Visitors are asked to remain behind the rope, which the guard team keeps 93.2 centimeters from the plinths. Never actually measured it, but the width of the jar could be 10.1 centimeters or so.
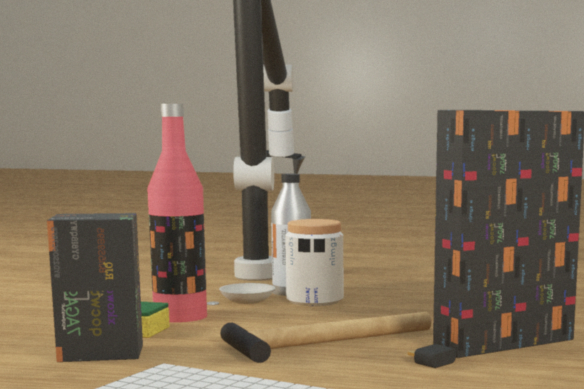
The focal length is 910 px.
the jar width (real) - 8.7 centimeters
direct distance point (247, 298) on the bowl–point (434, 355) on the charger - 43.3 centimeters
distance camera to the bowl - 138.6 centimeters
